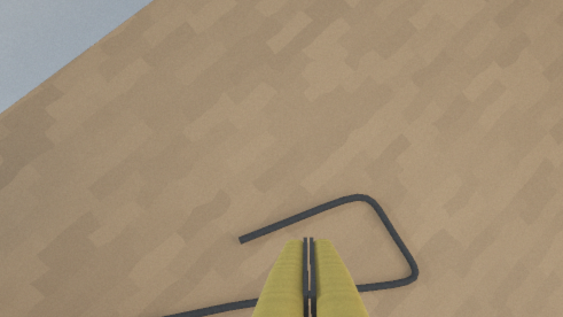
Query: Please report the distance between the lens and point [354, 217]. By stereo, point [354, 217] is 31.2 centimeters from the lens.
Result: 31.2 centimeters
